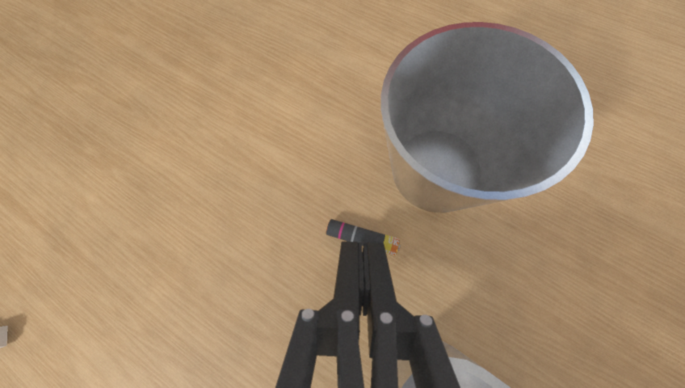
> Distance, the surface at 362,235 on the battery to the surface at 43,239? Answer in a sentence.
A string stretched from the surface at 362,235 on the battery to the surface at 43,239 would measure 215 mm.
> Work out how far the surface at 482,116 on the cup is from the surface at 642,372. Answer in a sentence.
The straight-line distance between the surface at 482,116 on the cup and the surface at 642,372 is 159 mm.
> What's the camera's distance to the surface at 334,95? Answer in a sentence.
The depth of the surface at 334,95 is 211 mm.
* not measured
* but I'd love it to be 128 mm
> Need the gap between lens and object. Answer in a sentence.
The depth at the surface at 334,95 is 211 mm.
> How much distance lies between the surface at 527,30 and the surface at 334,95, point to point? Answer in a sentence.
Taking depth into account, the surface at 527,30 and the surface at 334,95 are 156 mm apart.
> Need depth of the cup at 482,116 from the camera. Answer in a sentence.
Relative to the camera, the cup at 482,116 sits at a depth of 168 mm.
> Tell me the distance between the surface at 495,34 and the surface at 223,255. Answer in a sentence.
The vector from the surface at 495,34 to the surface at 223,255 has a length of 191 mm.
